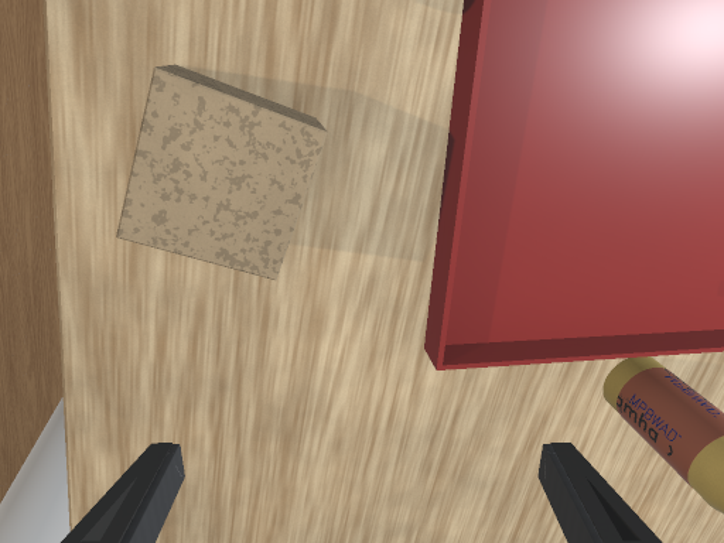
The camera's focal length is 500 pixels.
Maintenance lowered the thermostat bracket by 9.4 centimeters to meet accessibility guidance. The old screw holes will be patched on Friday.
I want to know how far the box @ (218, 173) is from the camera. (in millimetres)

Around 193 millimeters.

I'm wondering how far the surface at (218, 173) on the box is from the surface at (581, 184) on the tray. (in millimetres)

Around 196 millimeters.

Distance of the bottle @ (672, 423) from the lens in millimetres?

Around 289 millimeters.

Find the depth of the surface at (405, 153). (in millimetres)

Around 254 millimeters.

